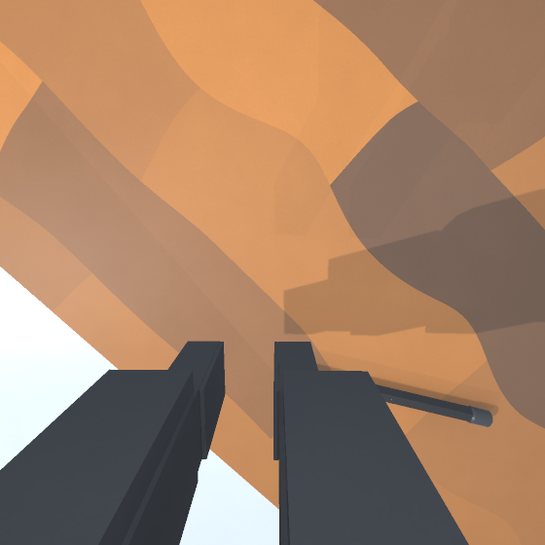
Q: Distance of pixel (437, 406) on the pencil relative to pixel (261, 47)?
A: My estimate is 181mm.
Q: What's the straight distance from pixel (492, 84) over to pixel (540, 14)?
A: Roughly 29mm in a straight line.
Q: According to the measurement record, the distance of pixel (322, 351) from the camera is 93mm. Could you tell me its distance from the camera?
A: The depth is 93mm.
